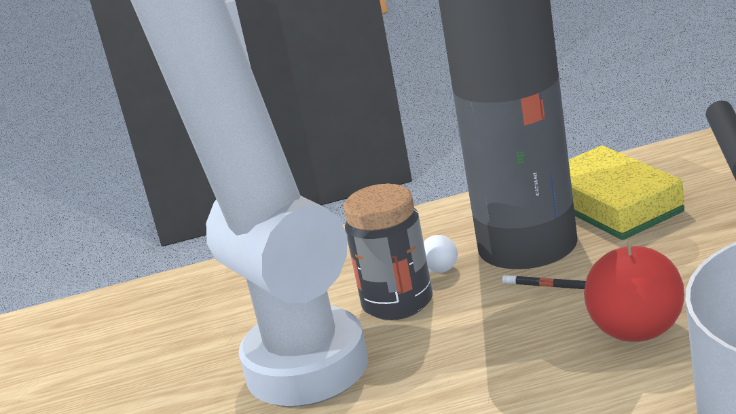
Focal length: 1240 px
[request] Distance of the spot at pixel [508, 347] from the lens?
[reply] Maybe 953 mm.
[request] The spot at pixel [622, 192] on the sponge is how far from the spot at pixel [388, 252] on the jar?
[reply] Close to 231 mm.
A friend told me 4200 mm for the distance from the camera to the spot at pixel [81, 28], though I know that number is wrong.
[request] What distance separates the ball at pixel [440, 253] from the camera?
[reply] 1054 mm from the camera.
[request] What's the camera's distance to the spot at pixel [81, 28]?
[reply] Roughly 4355 mm from the viewpoint.
